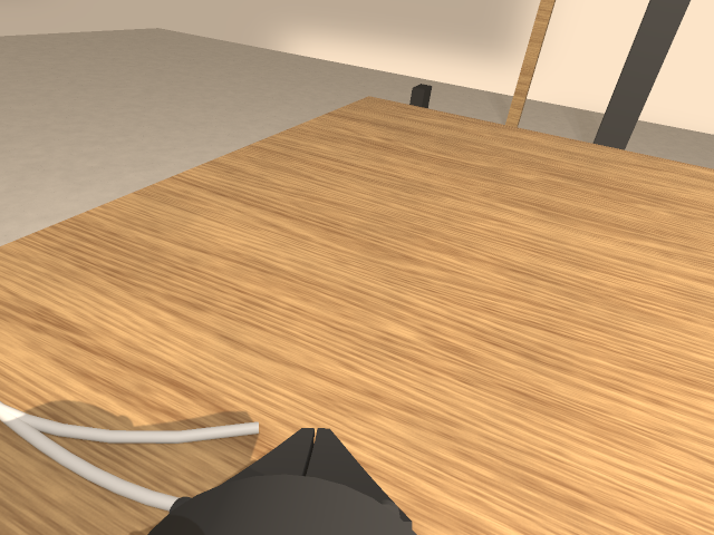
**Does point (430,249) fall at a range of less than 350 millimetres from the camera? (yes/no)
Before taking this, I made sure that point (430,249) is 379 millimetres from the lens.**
no

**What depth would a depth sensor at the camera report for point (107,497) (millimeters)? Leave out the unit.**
181

